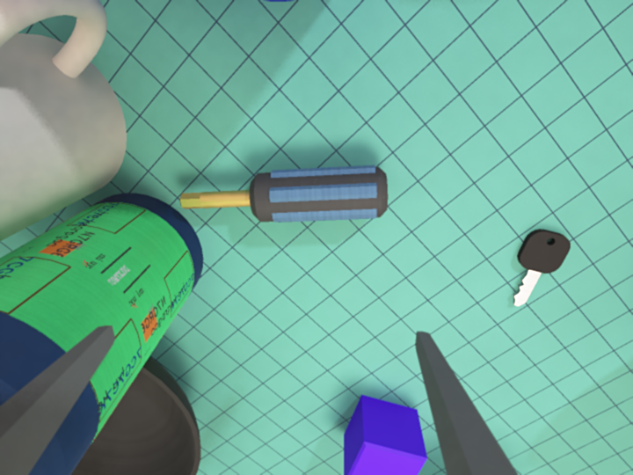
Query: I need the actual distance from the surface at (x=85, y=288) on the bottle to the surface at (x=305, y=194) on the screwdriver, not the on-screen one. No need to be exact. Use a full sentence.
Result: The straight-line distance between the surface at (x=85, y=288) on the bottle and the surface at (x=305, y=194) on the screwdriver is 4 in.
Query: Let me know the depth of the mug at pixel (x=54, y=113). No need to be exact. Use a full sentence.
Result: The scene depth at the mug at pixel (x=54, y=113) is 6 in.
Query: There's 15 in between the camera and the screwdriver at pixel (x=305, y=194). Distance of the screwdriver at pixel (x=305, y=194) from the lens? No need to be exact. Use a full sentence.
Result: Relative to the camera, the screwdriver at pixel (x=305, y=194) sits at a depth of 15 in.
